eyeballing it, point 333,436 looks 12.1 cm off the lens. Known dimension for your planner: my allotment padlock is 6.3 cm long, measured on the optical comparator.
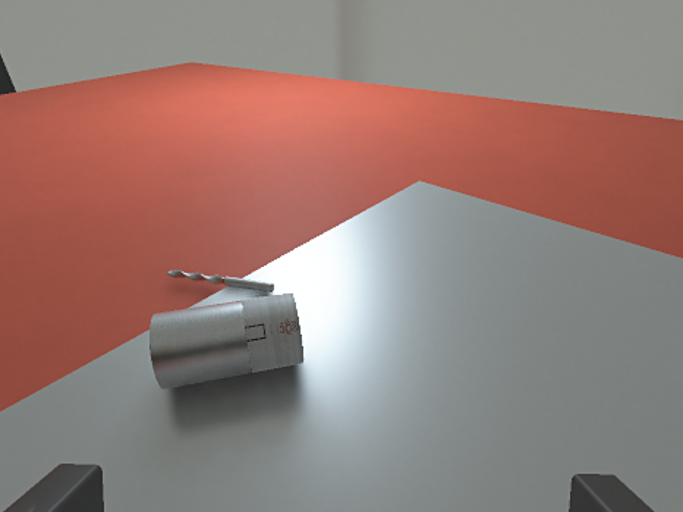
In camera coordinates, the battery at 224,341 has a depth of 17.2 cm.
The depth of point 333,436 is 16.4 cm.
